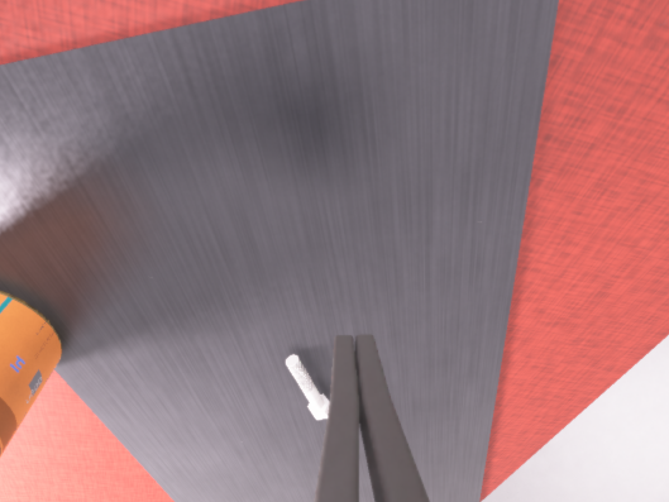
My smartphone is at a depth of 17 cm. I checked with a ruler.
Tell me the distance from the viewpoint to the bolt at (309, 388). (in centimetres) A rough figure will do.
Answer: About 23 cm.
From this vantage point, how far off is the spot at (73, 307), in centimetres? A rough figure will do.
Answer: 19 cm.
